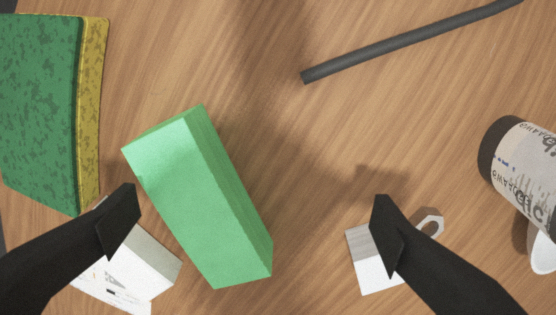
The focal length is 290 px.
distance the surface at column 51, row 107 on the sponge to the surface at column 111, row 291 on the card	6.4 inches.
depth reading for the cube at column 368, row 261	5.3 inches.
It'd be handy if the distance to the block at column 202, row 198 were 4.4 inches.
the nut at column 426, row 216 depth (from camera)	5.7 inches.
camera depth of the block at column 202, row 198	4.8 inches.
